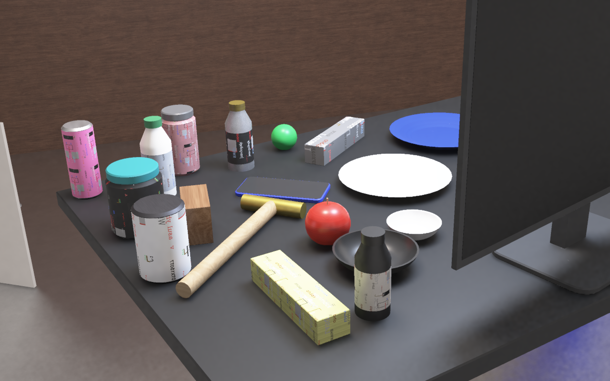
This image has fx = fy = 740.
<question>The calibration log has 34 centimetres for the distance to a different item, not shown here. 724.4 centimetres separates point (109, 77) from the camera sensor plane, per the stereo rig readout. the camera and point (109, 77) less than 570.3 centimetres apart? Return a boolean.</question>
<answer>false</answer>
